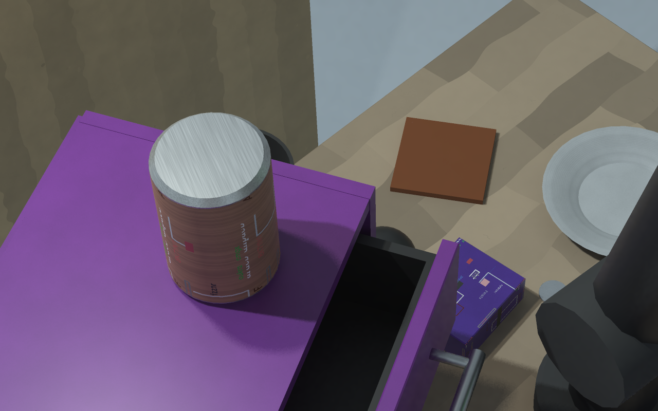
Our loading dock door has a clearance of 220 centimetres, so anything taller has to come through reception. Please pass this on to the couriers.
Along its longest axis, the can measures 13 centimetres.
